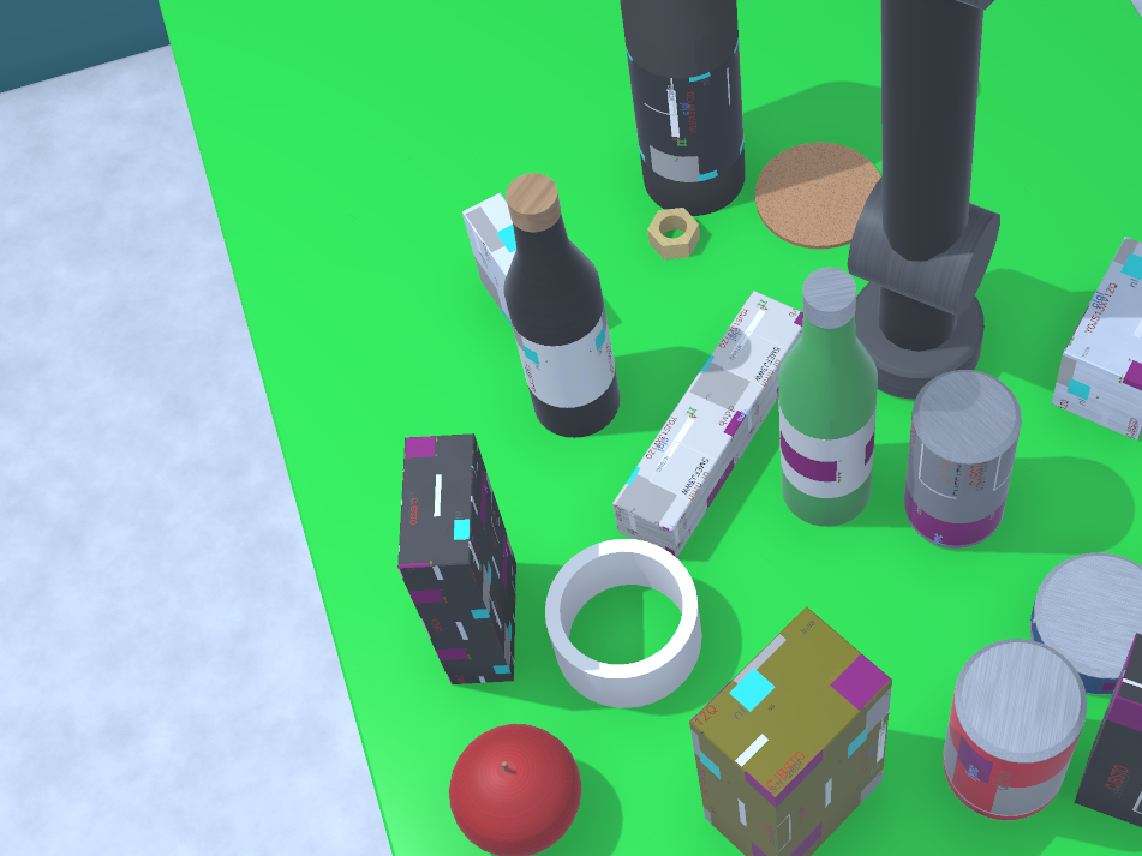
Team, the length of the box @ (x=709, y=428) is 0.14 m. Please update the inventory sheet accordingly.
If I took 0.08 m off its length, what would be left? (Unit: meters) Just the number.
0.06
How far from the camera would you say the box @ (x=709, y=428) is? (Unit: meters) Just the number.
0.855
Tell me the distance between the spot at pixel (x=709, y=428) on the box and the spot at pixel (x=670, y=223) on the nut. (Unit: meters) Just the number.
0.144
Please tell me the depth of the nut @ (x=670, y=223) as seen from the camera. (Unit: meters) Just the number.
0.946
